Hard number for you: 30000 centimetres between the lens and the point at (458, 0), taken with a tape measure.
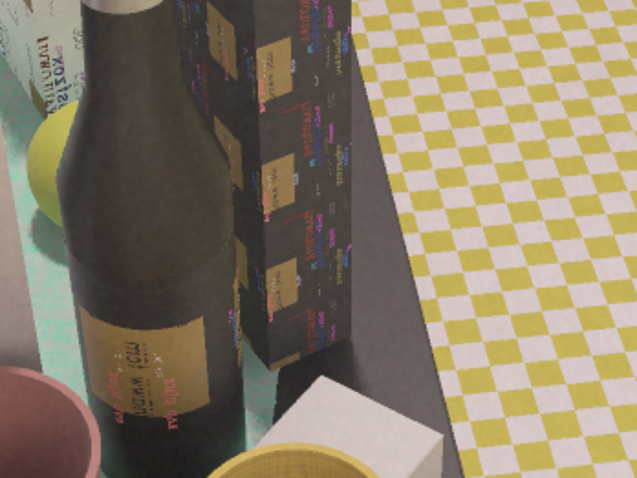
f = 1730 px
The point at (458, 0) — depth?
30000 centimetres can't be right. It looks like about 217.4 centimetres.
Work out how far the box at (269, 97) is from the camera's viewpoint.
Approx. 62.1 centimetres.
